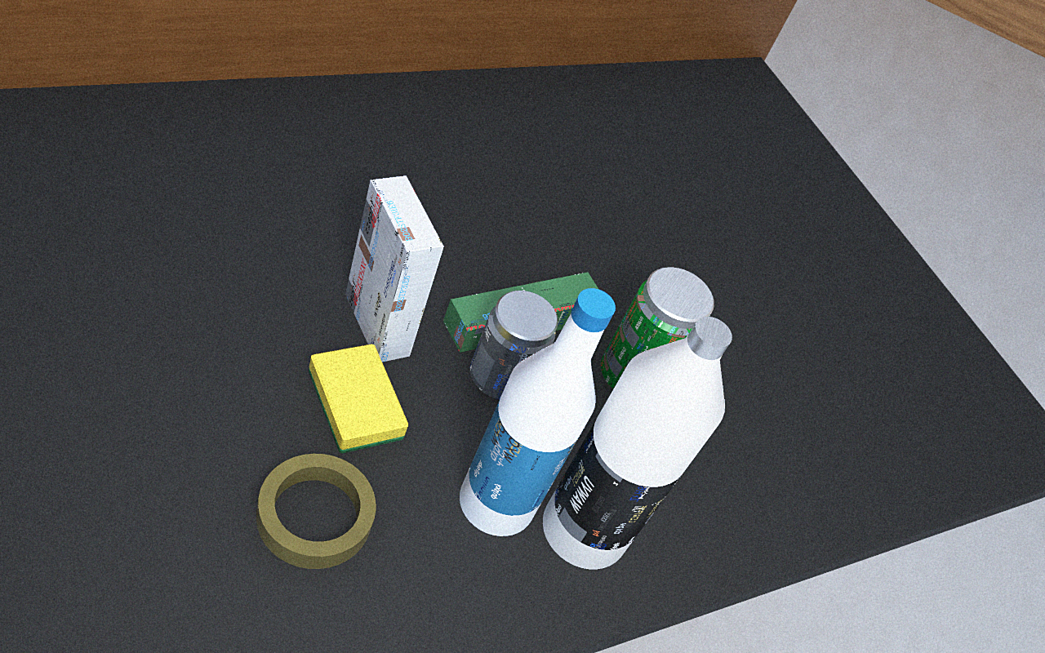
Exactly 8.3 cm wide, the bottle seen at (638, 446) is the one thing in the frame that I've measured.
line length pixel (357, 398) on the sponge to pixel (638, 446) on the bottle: 30.5 cm
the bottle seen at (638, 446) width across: 8.3 cm
